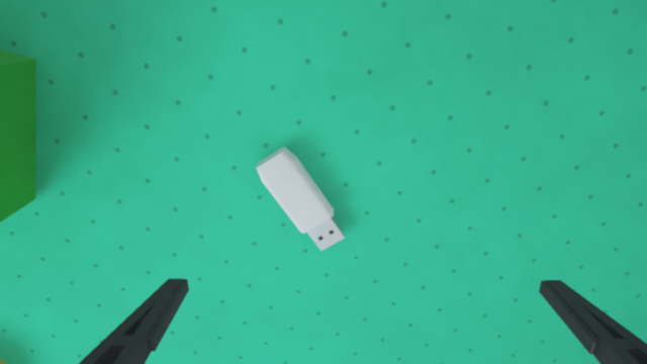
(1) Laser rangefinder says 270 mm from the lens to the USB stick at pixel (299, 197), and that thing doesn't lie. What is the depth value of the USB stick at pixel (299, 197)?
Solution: 270 mm
